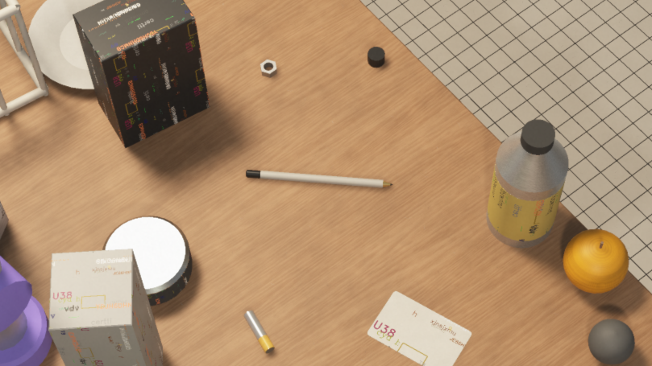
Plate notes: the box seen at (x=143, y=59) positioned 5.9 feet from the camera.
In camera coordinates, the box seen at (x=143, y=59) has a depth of 5.9 feet.
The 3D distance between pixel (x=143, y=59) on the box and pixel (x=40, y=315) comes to 1.2 feet.
